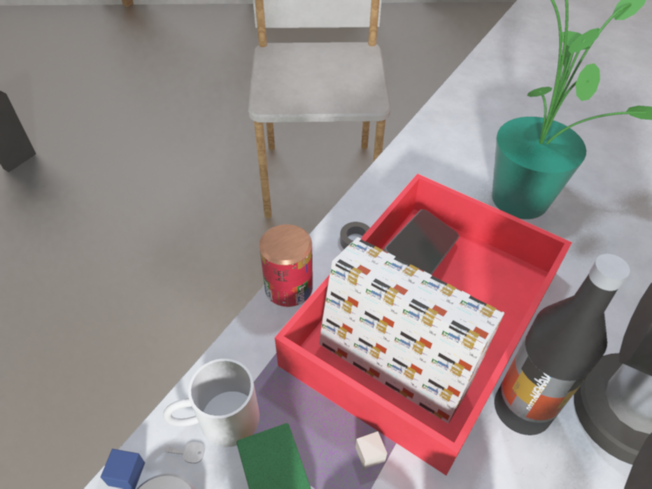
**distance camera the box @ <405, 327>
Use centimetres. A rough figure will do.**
67 cm.

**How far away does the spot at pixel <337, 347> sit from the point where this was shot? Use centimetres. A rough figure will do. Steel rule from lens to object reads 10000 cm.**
I think there's been a mix-up: it looks like 77 cm, not 10000 cm.

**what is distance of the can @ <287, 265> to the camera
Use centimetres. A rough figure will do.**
77 cm.

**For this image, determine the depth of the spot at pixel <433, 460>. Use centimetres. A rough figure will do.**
68 cm.

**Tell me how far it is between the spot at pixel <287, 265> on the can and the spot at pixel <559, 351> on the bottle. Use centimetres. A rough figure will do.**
36 cm.

